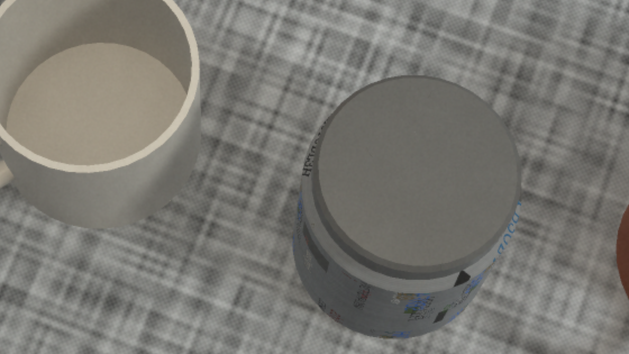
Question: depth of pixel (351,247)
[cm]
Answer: Maybe 58.5 cm.

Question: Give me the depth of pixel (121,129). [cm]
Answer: Looks like 69.8 cm.

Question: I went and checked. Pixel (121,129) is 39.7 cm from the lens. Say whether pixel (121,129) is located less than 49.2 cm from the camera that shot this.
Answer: yes

